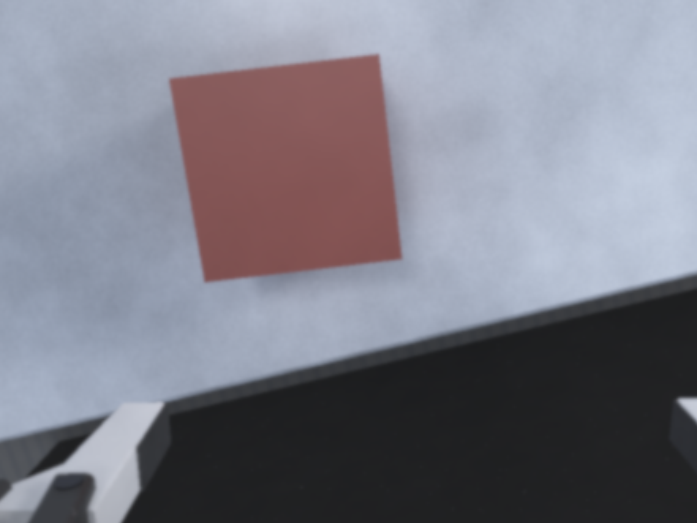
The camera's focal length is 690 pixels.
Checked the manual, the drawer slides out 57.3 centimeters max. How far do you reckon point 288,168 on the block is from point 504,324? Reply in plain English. Estimated: 82.9 centimeters.
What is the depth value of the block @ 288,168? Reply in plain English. Looks like 17.9 centimeters.
